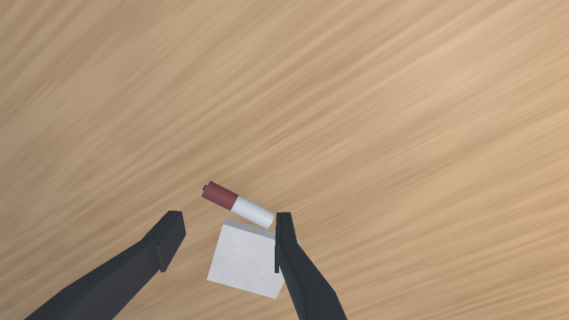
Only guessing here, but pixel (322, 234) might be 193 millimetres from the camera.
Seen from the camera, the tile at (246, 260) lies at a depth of 152 millimetres.
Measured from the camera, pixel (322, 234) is 149 millimetres away.
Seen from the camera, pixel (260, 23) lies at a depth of 104 millimetres.
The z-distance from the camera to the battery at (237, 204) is 132 millimetres.
